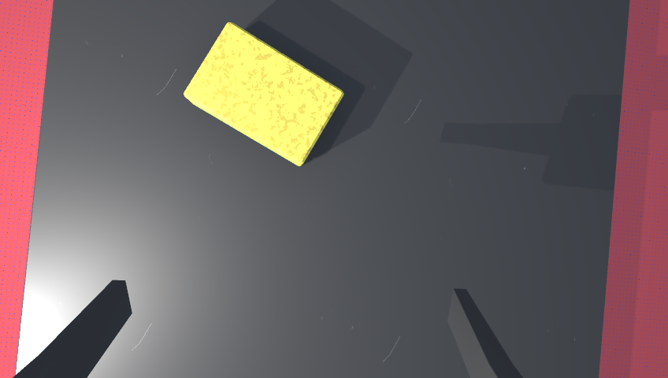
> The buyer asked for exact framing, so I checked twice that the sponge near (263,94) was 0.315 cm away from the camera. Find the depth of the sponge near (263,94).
I think there's been a mix-up: it looks like 0.315 meters, not 0.315 cm.
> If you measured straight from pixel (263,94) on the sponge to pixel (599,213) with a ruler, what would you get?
They're about 0.346 meters apart.
